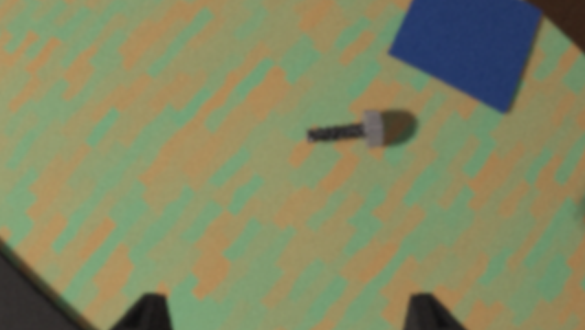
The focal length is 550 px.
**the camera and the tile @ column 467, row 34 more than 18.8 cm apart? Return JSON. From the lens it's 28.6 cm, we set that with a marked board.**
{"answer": true}

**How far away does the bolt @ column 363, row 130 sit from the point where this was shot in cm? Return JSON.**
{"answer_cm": 26.6}

